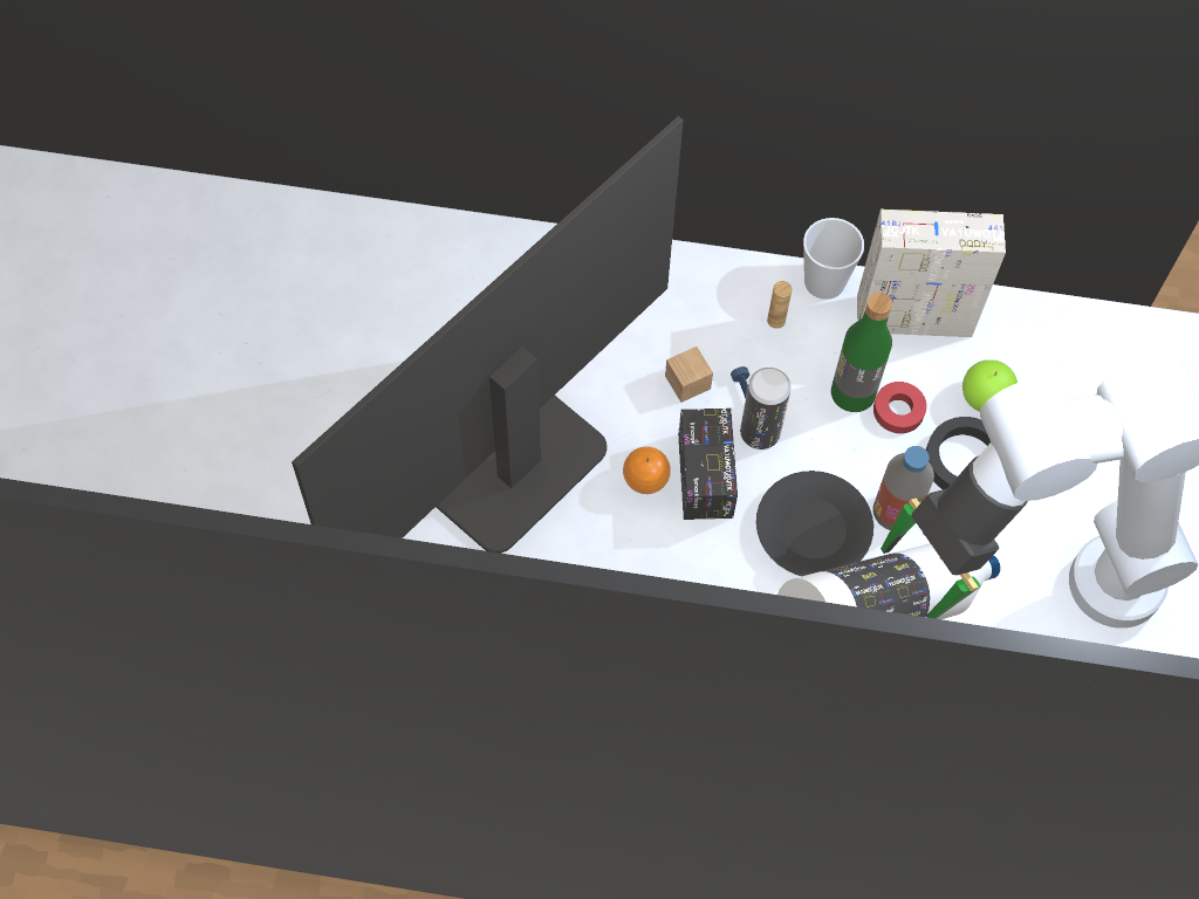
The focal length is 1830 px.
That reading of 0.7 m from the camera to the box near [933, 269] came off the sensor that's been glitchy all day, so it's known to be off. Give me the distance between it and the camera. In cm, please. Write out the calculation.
Actual size ≈ 16.5 cm
Edges: (864, 270), (995, 276)
Apparent size = √((995 - 864)² + (276 - 270)²) = 131 px
Distance = focal length · actual size / apparent size = 1830 · 16.5 / 131 = 230.5 cm
